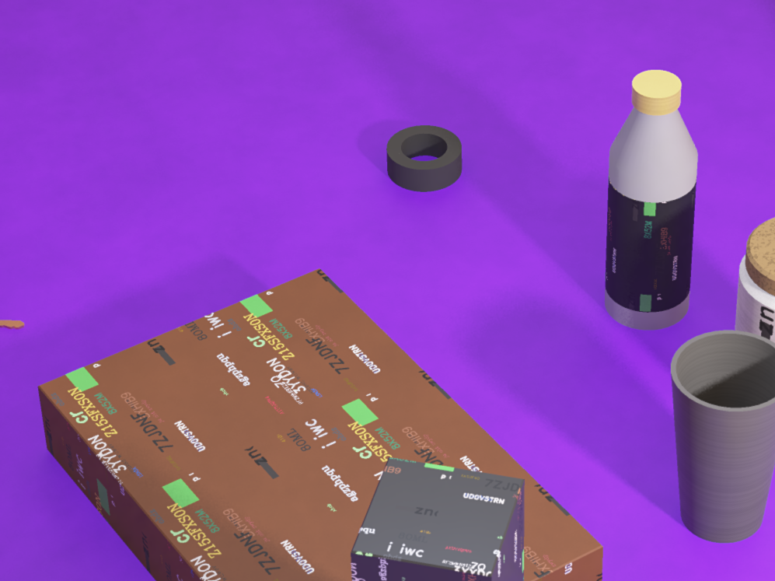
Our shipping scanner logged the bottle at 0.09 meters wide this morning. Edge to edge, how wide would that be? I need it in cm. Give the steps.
Actual span ≈ 9.0 cm (your figure)
So the width is 9.0 cm.
